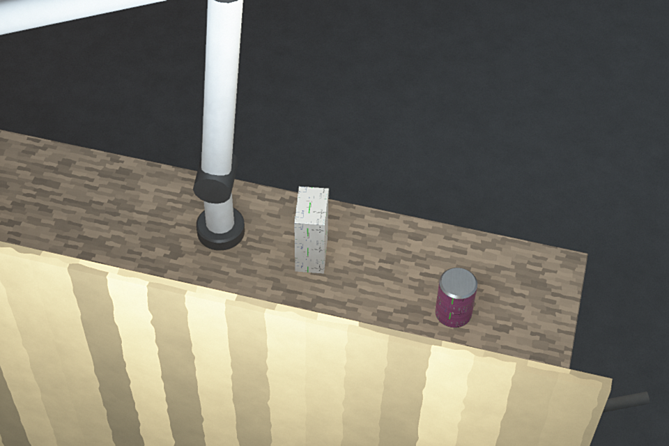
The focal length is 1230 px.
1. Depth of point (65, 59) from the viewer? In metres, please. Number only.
3.75
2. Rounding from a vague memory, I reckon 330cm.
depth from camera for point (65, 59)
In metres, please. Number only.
3.75
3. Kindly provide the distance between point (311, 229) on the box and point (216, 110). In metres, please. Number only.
0.32
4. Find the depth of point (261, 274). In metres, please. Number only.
2.51
